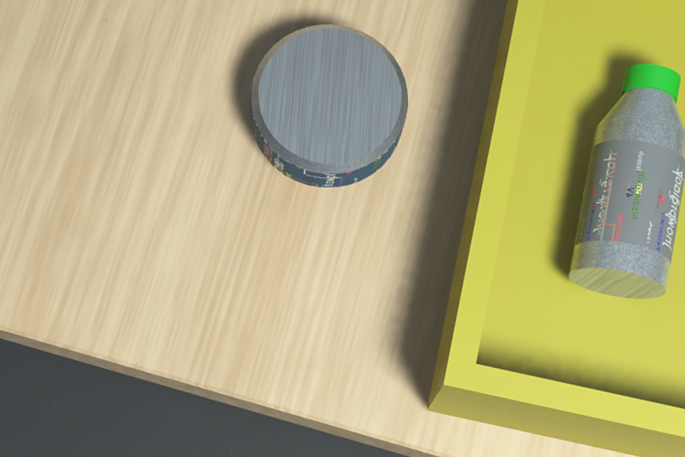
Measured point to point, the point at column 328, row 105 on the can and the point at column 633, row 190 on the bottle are 6.6 in apart.
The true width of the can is 3.3 in.
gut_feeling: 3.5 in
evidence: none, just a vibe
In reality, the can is 3.3 in wide.
